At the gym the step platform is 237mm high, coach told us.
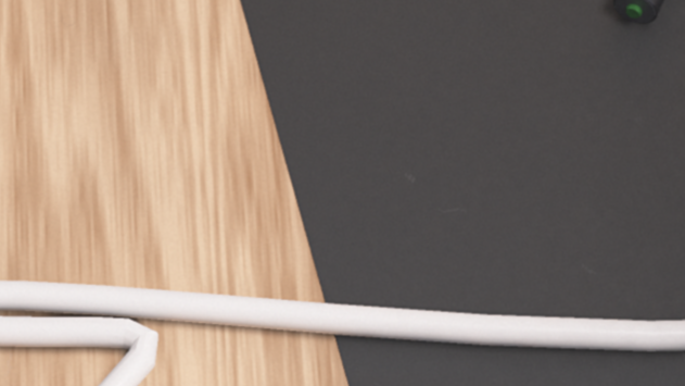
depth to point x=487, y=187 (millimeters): 633
